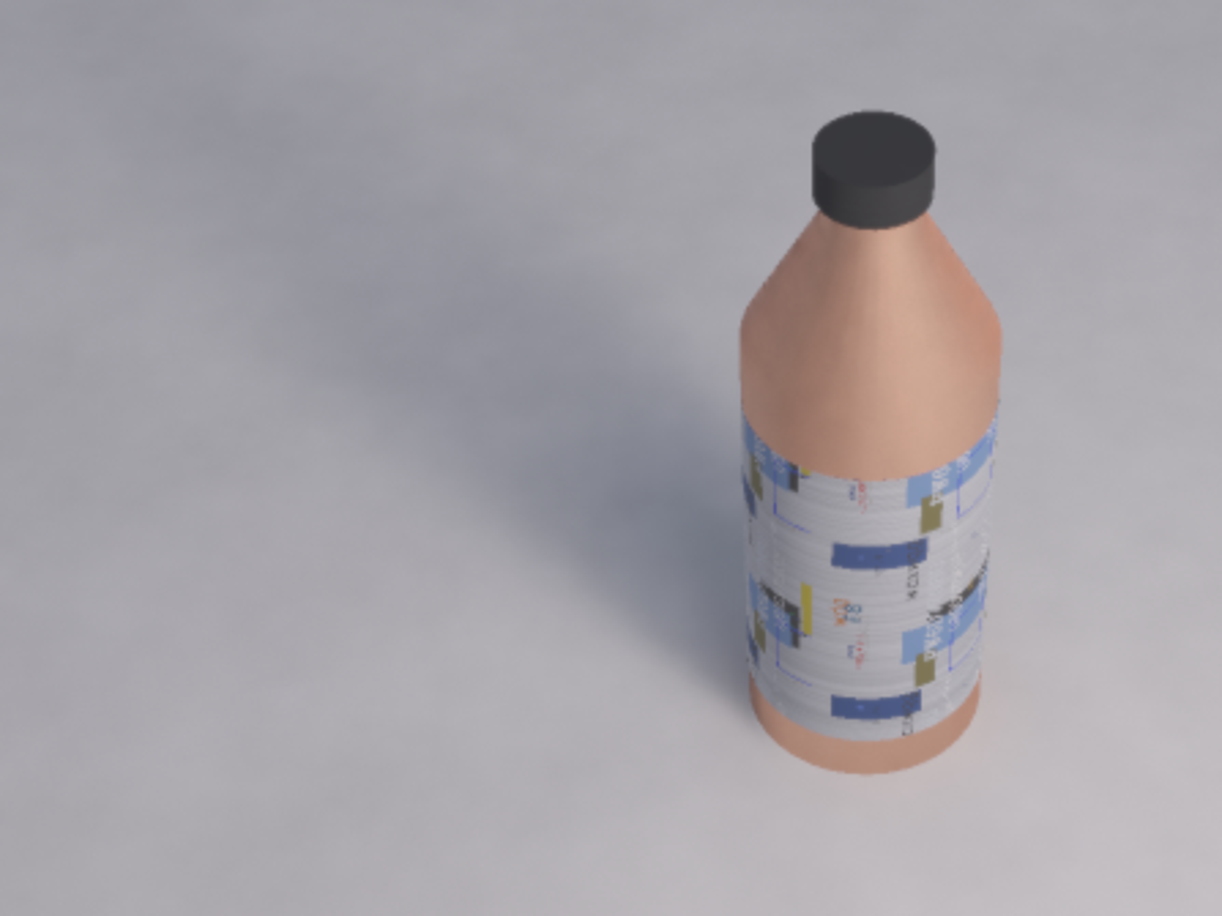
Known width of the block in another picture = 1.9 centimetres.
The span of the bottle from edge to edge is 7 centimetres.
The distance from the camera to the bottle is 69 centimetres.
